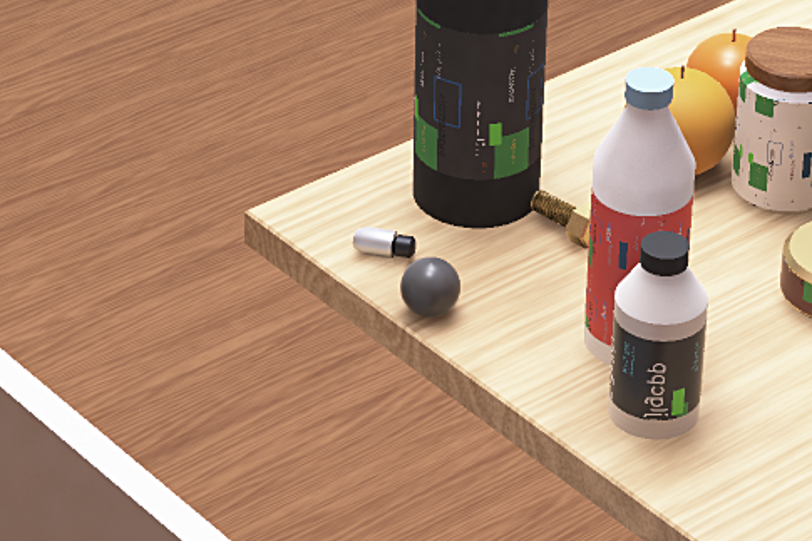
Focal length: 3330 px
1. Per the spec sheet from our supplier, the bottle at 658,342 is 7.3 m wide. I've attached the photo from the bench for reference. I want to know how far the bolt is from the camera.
2.27 m
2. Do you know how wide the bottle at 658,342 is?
I think there's been a mix-up: it looks like 0.06 m, not 7.3 m.
